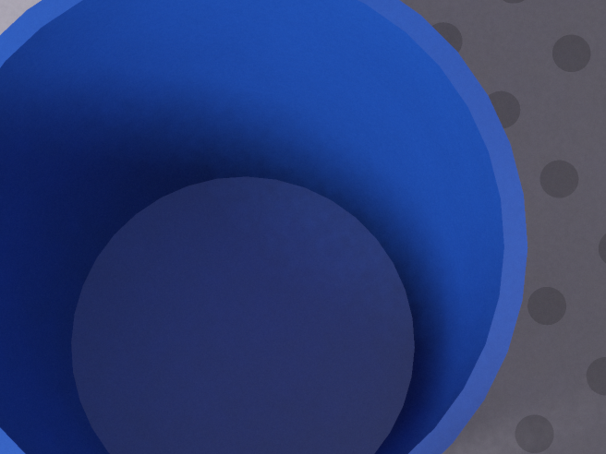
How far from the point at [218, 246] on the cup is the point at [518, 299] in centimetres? About 9.5cm
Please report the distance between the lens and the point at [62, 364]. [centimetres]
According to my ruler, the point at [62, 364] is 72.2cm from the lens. 72.2cm
